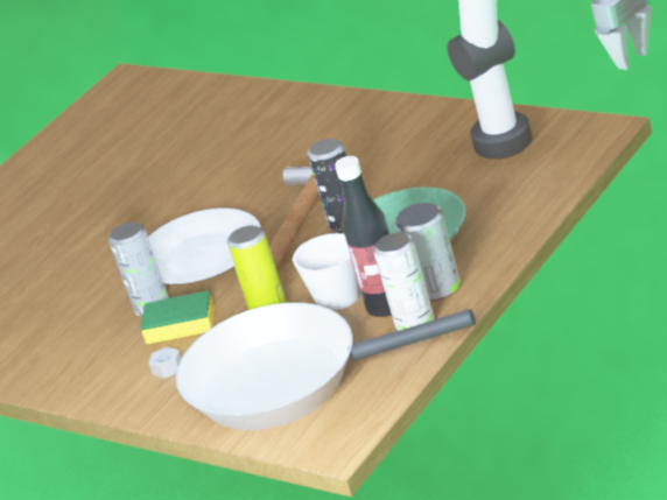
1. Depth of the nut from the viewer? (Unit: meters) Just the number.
2.92
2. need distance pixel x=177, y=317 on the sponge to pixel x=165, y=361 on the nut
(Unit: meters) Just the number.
0.09
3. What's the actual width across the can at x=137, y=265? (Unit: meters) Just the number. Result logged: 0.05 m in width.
0.05
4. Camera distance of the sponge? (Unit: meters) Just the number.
2.96
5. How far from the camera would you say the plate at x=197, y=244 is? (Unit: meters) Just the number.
3.16
